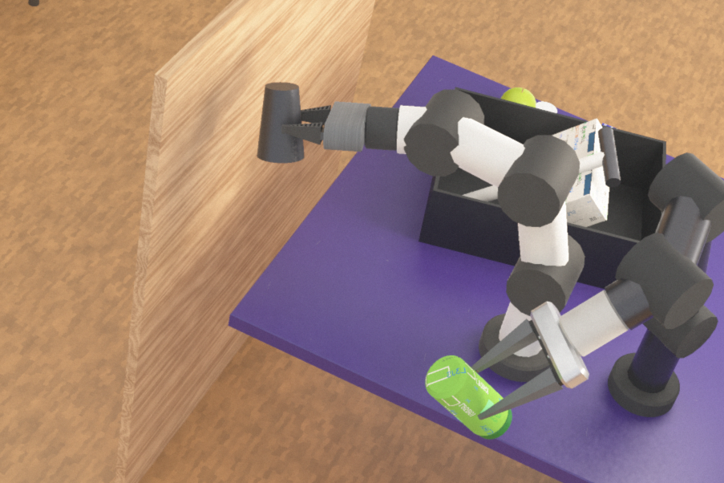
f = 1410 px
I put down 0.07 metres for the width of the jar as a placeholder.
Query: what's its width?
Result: 0.06 metres
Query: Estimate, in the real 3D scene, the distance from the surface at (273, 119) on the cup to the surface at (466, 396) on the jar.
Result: 0.57 metres
